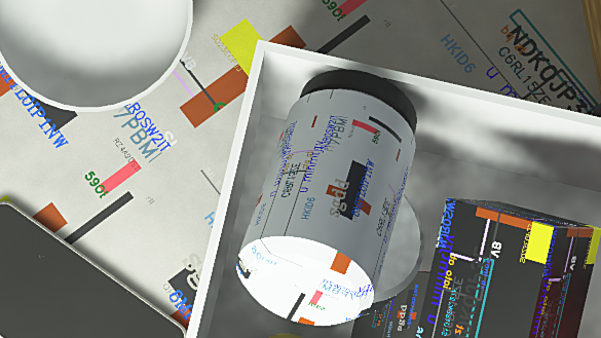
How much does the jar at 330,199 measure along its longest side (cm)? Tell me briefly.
I'd put the jar at 330,199 at 14.1 cm.
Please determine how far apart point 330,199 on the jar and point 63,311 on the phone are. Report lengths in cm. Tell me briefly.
It comes to 26.7 cm.
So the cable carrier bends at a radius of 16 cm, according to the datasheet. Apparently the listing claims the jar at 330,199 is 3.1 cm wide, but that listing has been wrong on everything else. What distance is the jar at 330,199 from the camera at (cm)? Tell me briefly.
Around 79.7 cm.
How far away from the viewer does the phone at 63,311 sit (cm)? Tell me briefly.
Around 99.9 cm.
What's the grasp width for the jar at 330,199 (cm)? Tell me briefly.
Probably around 7.1 cm.
